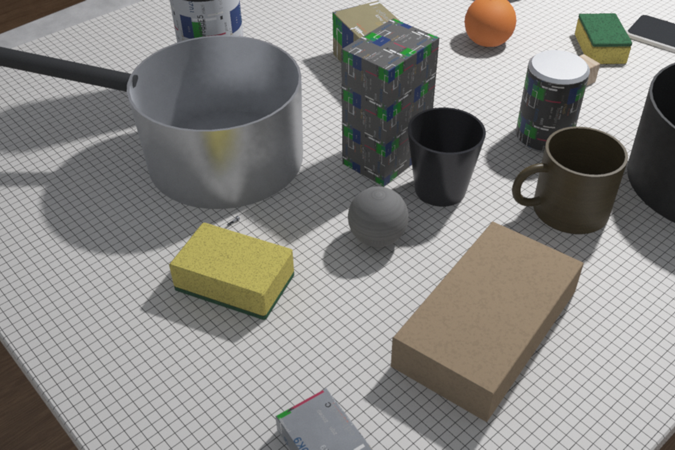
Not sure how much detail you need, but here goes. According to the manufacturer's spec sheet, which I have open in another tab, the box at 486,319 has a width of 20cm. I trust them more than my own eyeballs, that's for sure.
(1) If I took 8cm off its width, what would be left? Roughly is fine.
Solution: 12cm.
